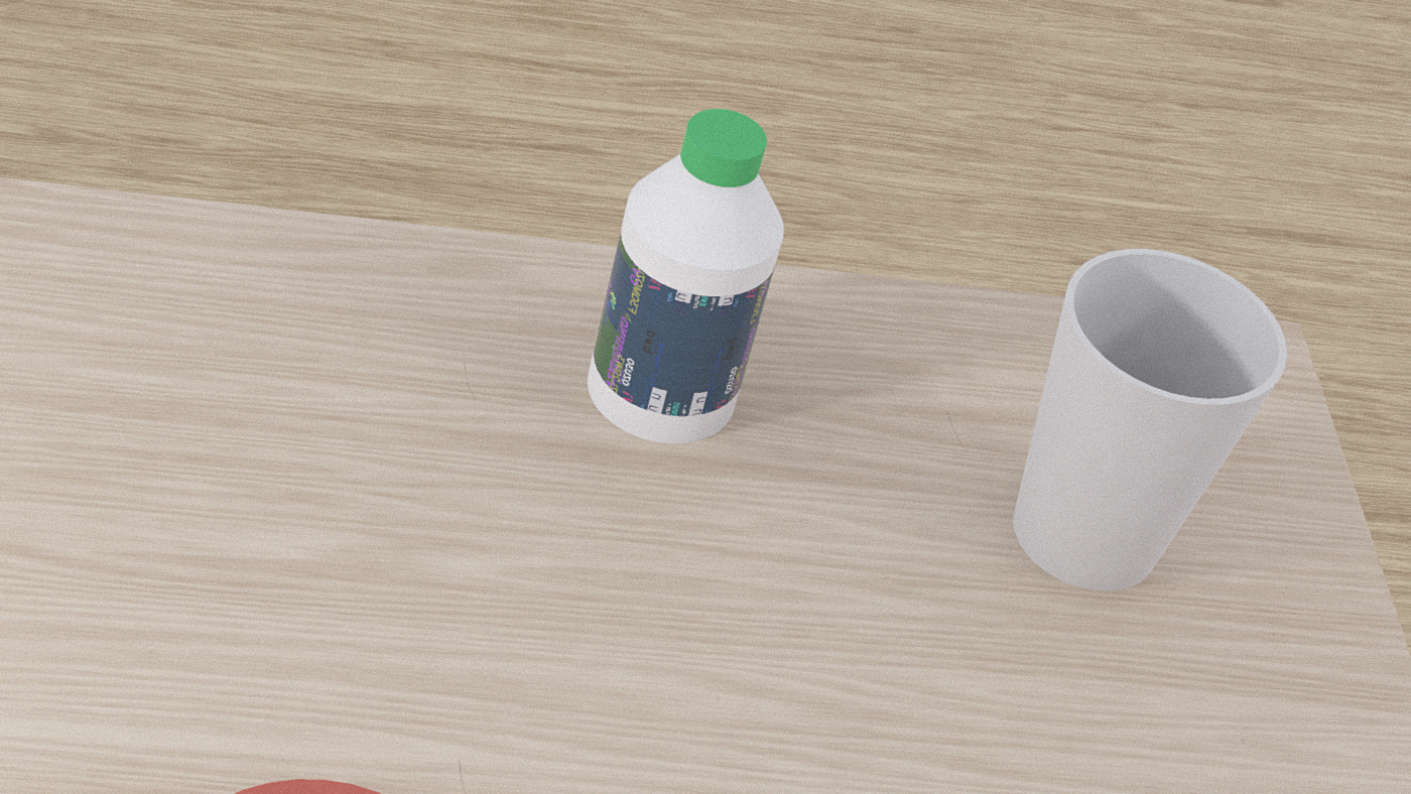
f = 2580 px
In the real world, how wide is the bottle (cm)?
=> 5.9cm.
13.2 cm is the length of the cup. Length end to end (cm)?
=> 13.2cm.
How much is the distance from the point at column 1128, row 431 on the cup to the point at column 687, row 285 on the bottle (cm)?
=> 17.1cm.
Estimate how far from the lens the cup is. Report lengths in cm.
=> 93.5cm.
